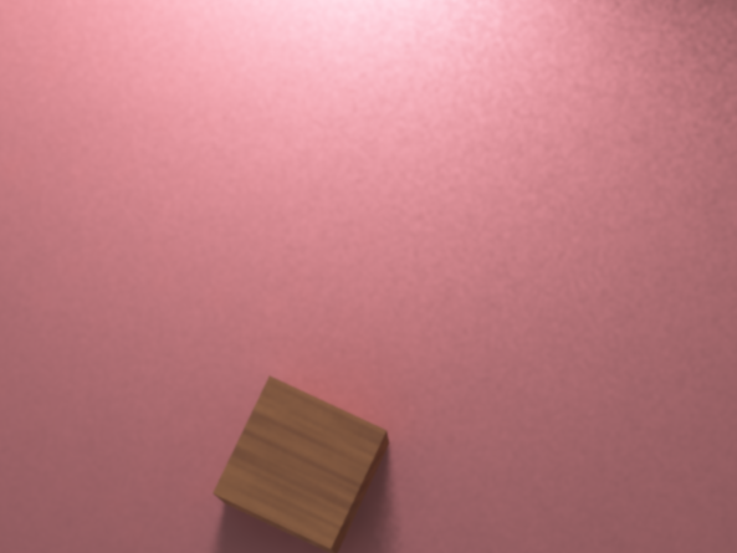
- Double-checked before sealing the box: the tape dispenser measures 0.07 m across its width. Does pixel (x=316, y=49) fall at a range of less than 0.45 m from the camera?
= no
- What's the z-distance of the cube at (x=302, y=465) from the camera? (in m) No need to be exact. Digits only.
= 0.64
